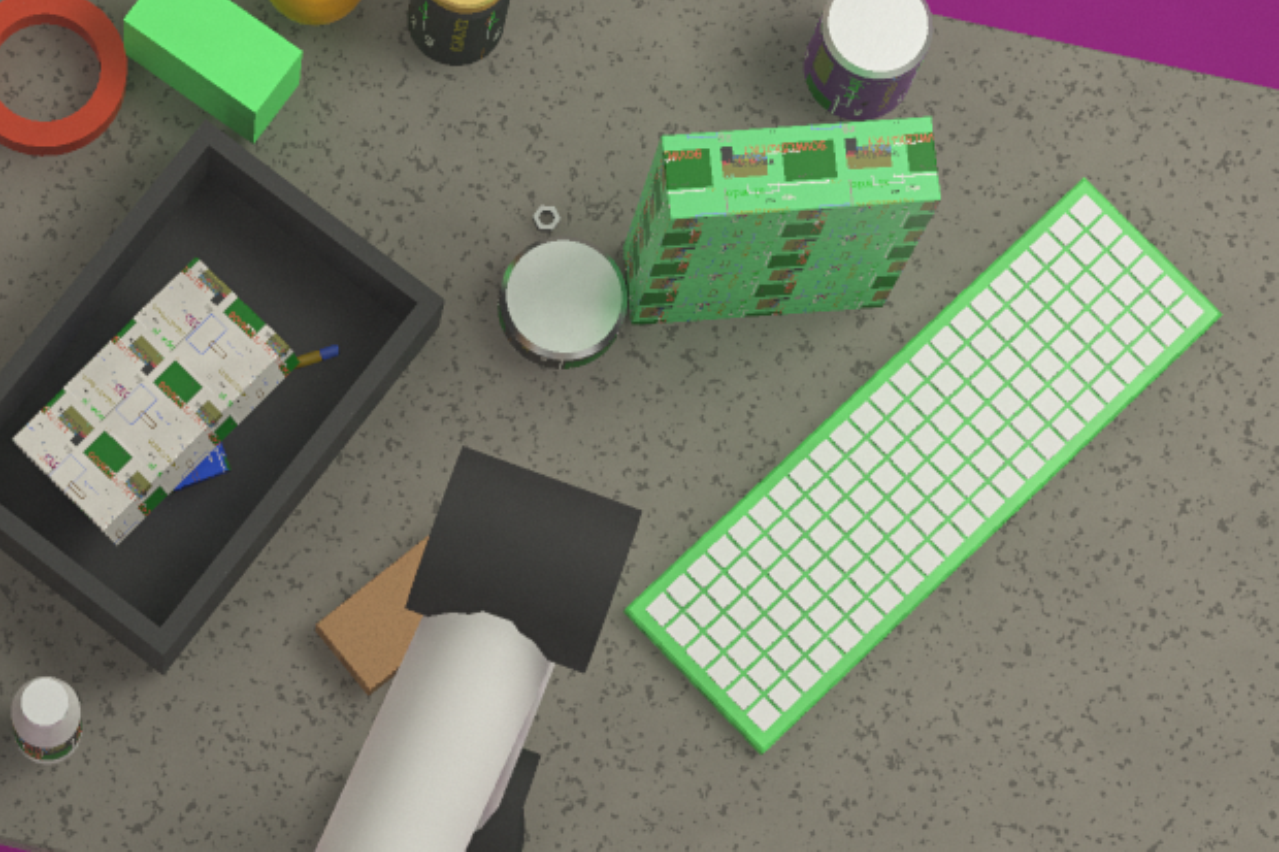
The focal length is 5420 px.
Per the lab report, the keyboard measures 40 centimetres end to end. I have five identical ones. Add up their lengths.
200 centimetres

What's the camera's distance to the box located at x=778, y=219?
312 centimetres

